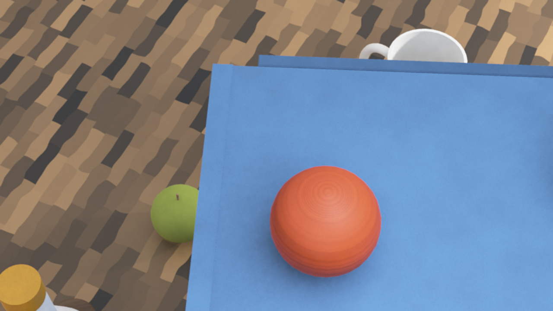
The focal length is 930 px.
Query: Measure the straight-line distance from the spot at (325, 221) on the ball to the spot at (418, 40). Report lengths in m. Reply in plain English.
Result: The straight-line distance between the spot at (325, 221) on the ball and the spot at (418, 40) is 0.603 meters.
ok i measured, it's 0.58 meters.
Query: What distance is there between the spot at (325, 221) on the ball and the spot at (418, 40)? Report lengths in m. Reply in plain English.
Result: The vector from the spot at (325, 221) on the ball to the spot at (418, 40) has a length of 0.58 meters.
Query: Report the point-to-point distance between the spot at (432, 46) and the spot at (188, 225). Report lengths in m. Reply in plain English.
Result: The vector from the spot at (432, 46) to the spot at (188, 225) has a length of 0.319 meters.
